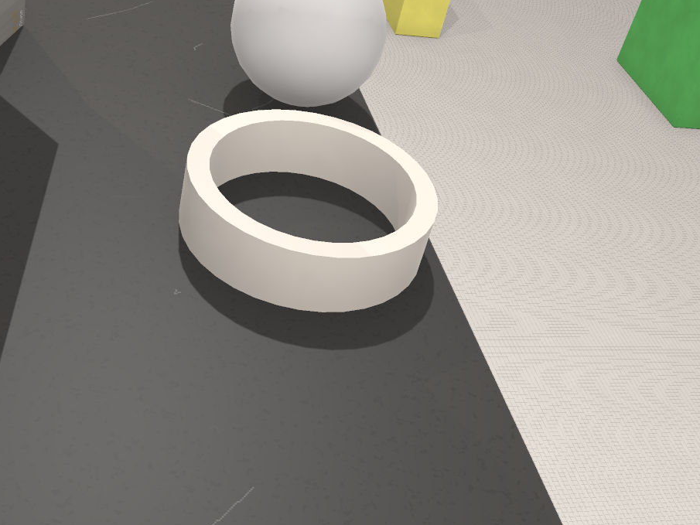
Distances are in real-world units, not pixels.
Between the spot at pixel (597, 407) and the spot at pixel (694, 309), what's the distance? 40.7cm
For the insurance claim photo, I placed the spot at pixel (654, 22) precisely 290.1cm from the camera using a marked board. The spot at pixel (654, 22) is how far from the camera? 290.1cm
